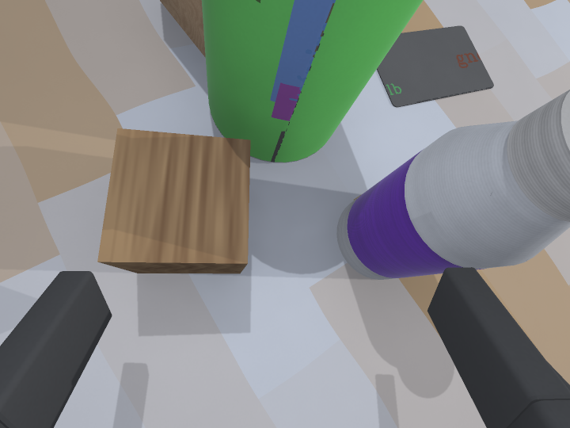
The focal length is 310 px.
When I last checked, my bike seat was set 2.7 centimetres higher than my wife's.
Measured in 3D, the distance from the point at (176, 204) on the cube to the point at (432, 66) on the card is 20 centimetres.
